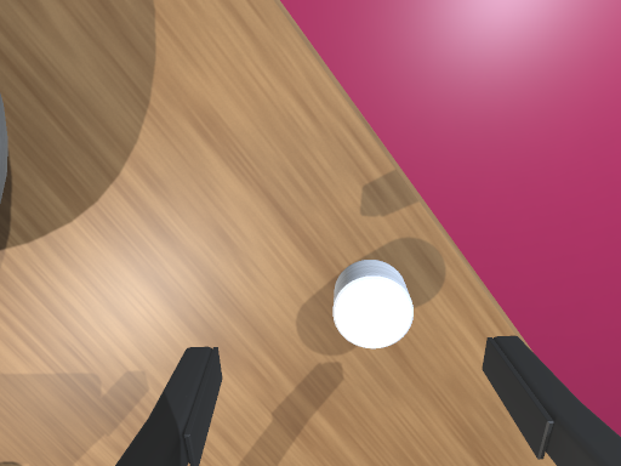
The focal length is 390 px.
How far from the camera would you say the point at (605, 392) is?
Roughly 101.4 cm from the viewpoint.

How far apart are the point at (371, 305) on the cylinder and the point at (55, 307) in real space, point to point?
About 16 cm, straight-line.

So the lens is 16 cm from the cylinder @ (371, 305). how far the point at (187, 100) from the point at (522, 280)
101.7 cm

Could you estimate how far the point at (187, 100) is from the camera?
16.6 cm from the camera.

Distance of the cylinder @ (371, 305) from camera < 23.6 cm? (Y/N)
Y

